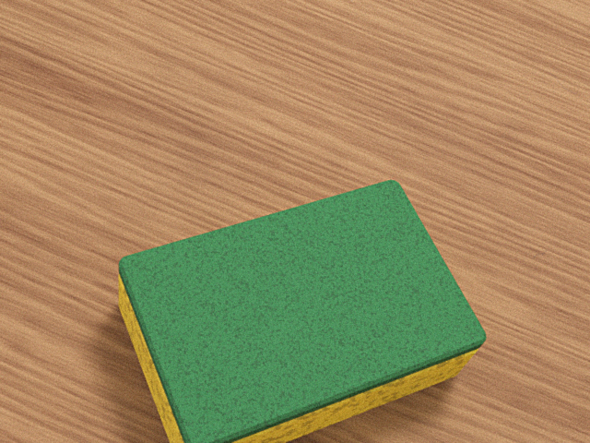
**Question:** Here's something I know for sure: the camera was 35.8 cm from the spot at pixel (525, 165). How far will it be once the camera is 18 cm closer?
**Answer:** 17.8 cm

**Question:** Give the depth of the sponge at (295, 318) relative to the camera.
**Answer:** 27.1 cm

